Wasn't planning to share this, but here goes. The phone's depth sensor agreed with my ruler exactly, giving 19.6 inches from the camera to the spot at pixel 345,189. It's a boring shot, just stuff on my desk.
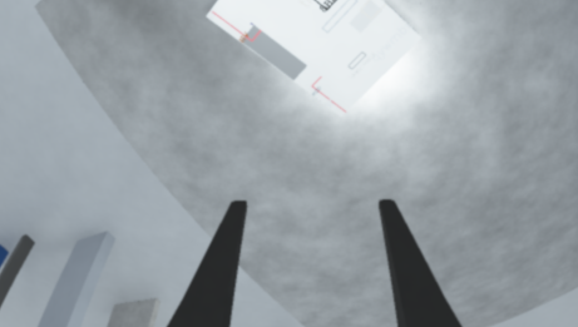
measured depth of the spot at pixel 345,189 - 19.6 inches
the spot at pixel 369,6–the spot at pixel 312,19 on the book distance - 2.2 inches
